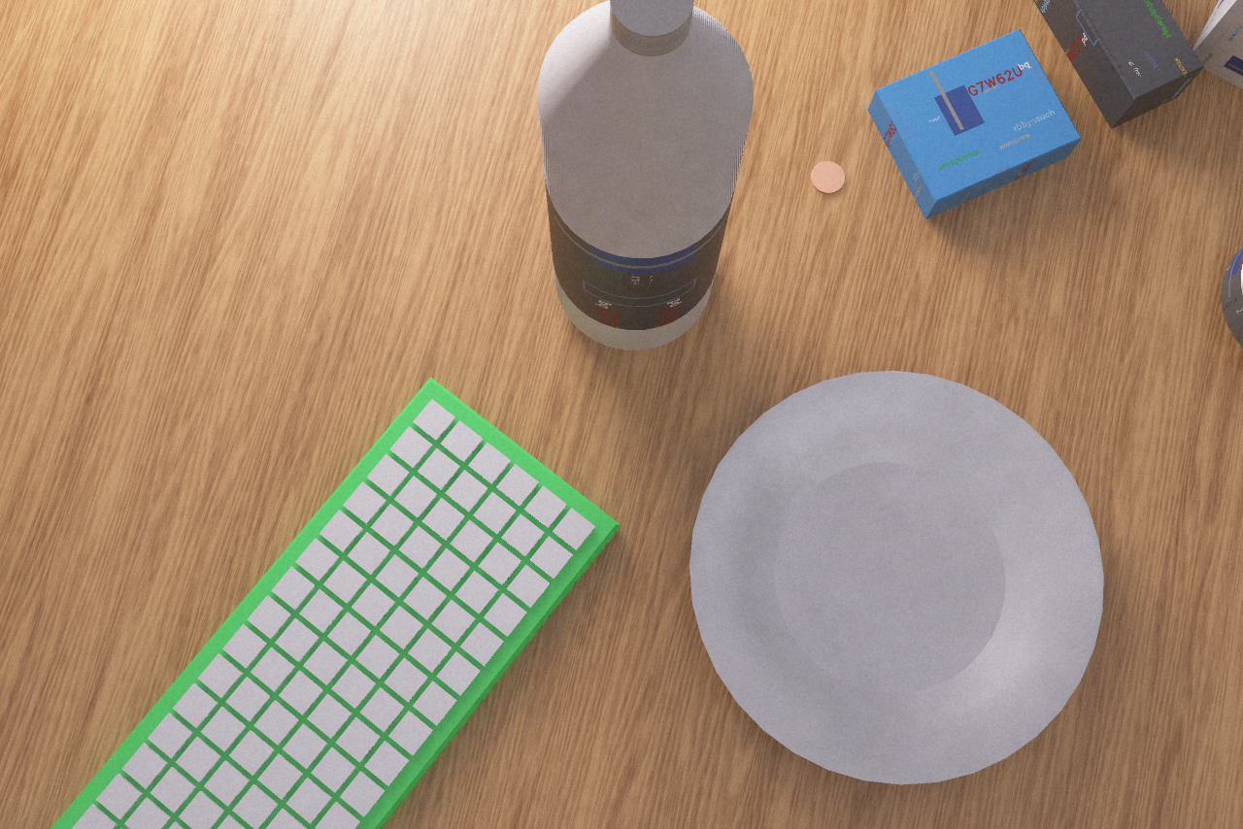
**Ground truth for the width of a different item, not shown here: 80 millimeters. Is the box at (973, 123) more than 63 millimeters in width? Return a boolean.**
true

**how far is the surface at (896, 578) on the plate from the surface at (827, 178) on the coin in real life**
about 228 millimeters

